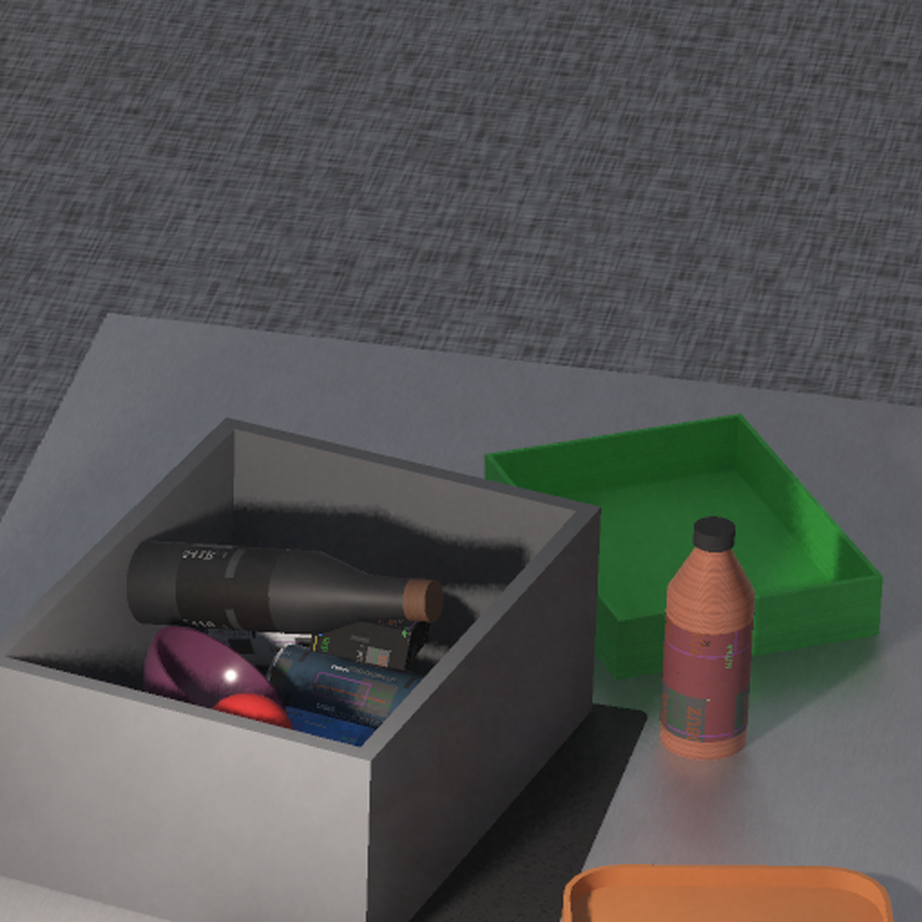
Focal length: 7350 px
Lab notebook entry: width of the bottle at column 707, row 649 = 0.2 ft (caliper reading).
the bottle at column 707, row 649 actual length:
0.6 ft
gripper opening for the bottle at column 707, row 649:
0.2 ft
